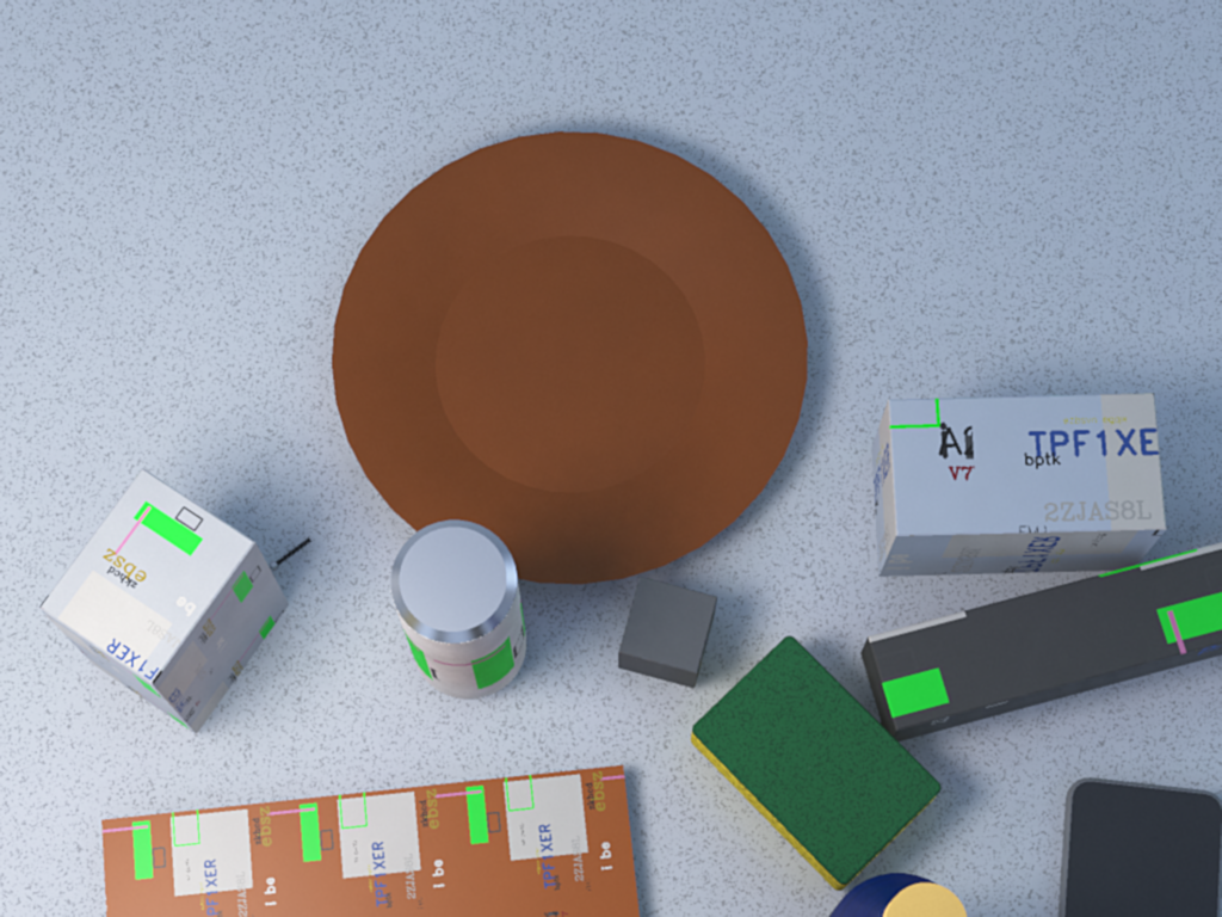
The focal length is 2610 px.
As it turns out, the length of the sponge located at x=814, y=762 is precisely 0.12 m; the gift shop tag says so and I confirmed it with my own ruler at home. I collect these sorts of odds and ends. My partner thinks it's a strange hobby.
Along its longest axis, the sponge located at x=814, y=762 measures 0.12 m.
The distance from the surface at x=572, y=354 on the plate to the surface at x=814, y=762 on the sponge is 0.28 m.
